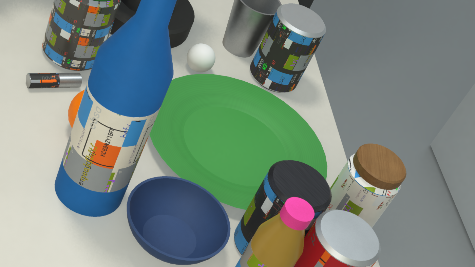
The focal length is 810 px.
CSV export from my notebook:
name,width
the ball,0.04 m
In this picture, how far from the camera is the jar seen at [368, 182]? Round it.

0.95 m.

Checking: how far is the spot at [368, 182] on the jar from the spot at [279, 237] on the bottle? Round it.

0.21 m.

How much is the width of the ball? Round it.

0.04 m.

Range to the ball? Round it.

1.13 m.

